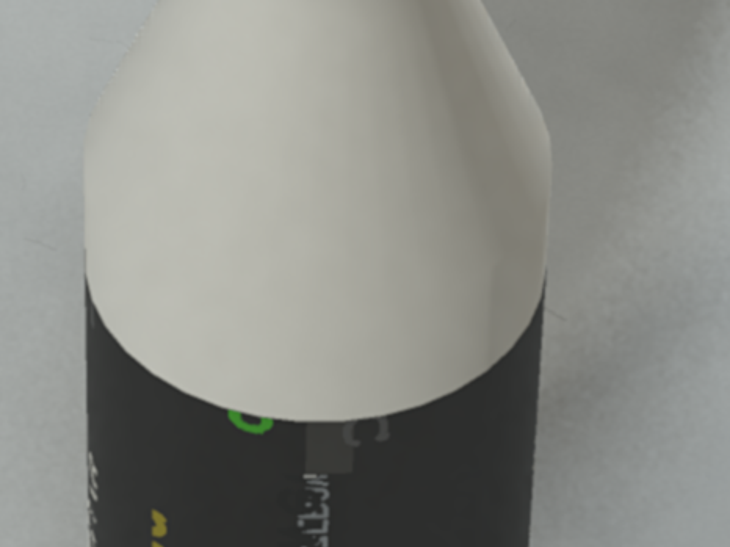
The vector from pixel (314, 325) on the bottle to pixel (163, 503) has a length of 4 cm.
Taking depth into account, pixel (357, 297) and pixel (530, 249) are 2.5 cm apart.
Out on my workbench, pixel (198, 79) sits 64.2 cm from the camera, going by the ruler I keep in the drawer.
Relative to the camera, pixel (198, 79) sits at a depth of 64.2 cm.
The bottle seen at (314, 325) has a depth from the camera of 64.7 cm.
